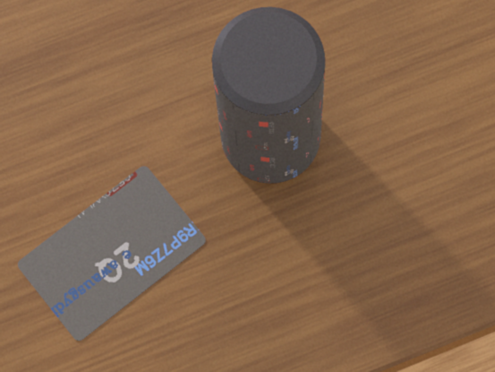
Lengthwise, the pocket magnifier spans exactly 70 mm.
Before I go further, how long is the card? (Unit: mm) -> 86 mm
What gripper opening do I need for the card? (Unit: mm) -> 53 mm
